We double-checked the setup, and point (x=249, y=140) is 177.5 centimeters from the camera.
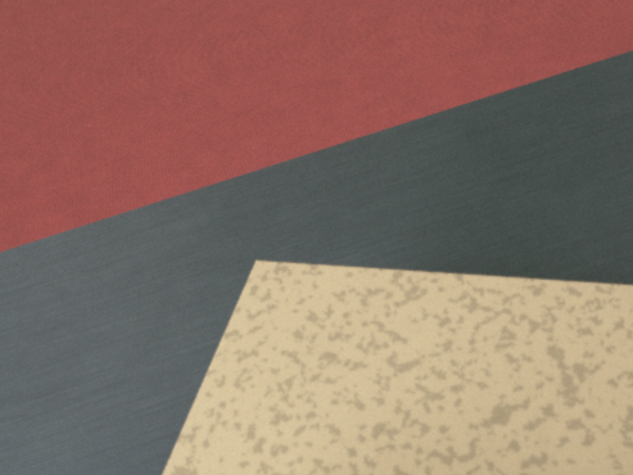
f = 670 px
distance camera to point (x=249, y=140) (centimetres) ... 177.5
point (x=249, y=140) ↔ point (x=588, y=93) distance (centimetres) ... 153.7
